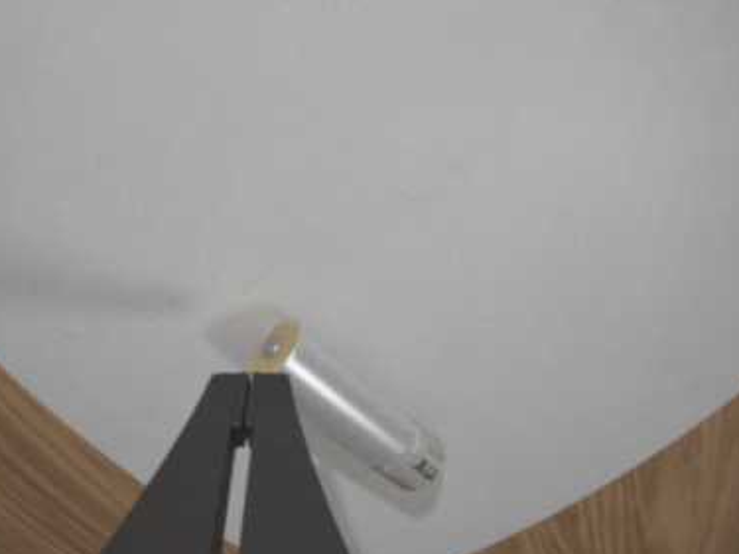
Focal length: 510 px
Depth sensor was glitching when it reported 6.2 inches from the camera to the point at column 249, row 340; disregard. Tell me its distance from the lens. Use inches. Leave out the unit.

5.7

